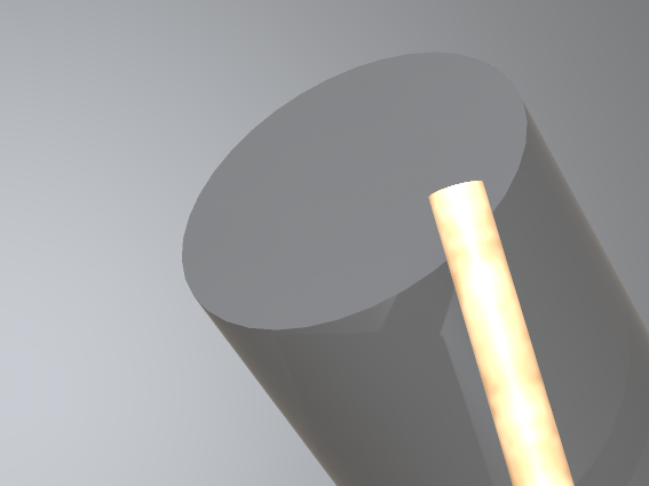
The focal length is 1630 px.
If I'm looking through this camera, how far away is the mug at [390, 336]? 299 mm
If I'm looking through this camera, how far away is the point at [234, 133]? 541 mm
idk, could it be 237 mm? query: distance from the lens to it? 541 mm
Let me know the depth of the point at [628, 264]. 535 mm
